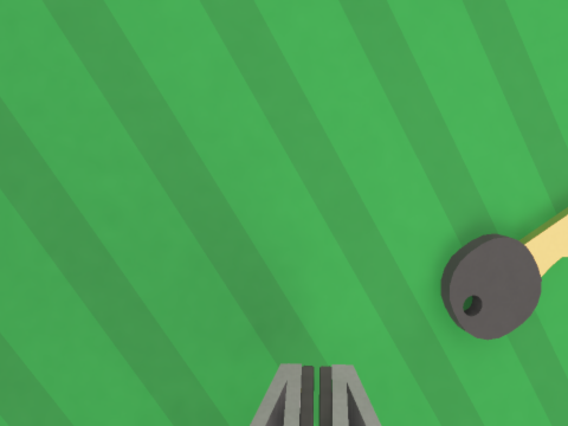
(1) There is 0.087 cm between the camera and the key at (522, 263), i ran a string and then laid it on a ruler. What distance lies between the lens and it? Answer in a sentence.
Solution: It looks closer to 11.6 cm, so I'd double-check that 0.087 cm.
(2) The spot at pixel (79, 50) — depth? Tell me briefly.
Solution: 9.5 cm, roughly.
